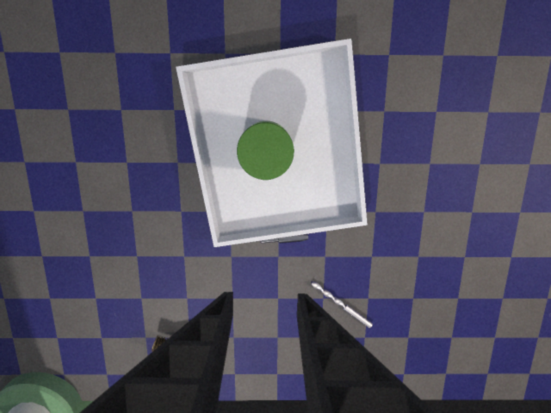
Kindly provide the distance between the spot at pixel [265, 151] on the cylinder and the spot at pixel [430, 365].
0.304 m
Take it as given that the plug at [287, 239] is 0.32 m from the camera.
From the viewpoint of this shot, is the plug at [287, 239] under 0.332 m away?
yes
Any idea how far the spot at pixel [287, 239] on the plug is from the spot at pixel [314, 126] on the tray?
0.103 m
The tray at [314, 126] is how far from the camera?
0.297 m
